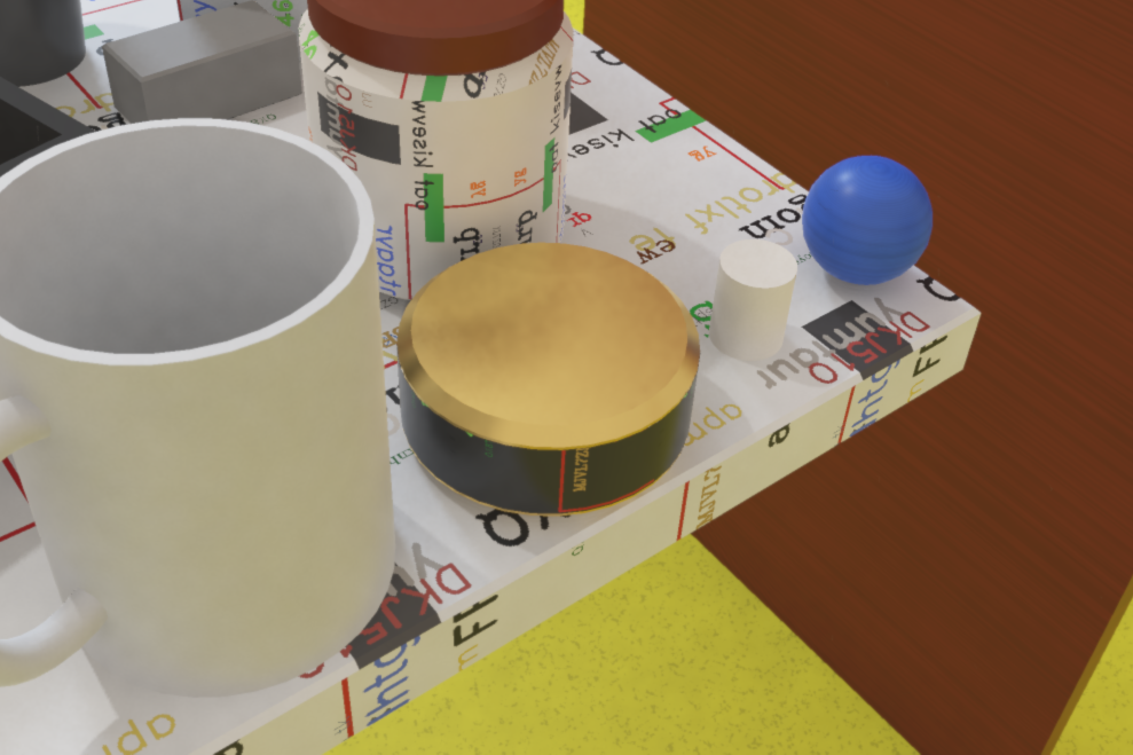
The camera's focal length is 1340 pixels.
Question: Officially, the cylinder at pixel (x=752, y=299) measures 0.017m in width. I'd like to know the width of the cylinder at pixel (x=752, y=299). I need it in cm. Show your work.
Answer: Real size ≈ 1.7 cm, as given
Answer: 1.7 cm
